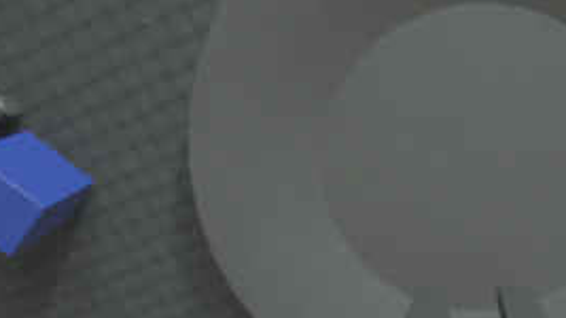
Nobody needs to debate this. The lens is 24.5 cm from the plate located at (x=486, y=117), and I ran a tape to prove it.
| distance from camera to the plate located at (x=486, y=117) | 24.5 cm |
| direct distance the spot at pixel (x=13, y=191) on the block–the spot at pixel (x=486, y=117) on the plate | 19.3 cm |
